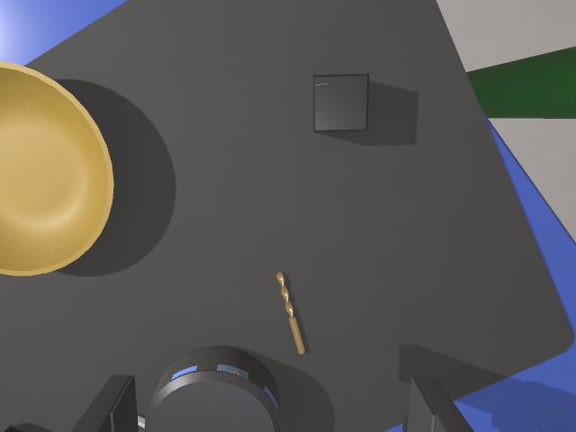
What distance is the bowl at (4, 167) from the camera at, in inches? Roughly 9.3 inches.
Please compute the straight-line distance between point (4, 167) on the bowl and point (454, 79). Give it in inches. The distance is about 10.5 inches.
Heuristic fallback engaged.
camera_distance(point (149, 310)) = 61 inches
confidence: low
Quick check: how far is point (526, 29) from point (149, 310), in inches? Roughly 38.2 inches in a straight line.
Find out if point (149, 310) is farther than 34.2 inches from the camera No
